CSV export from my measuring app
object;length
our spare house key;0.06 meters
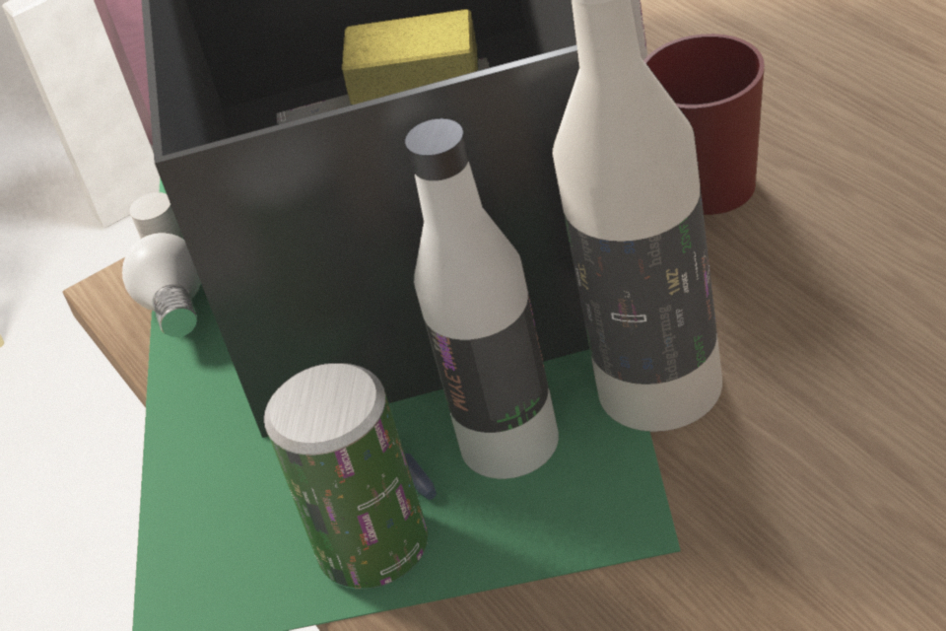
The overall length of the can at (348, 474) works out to 0.132 meters.
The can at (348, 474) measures 0.064 meters across.
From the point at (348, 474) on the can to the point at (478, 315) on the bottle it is 0.111 meters.
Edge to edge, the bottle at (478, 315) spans 0.058 meters.
